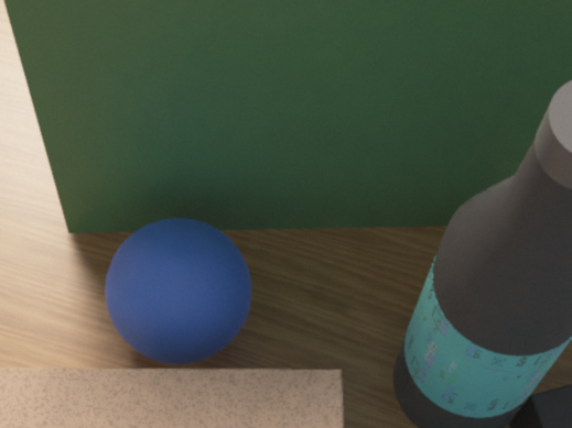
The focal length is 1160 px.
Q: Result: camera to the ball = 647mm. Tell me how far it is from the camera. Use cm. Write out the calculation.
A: Depth ≈ 64.7 cm, as given
No estimate is needed, so the answer is 64.7 cm.
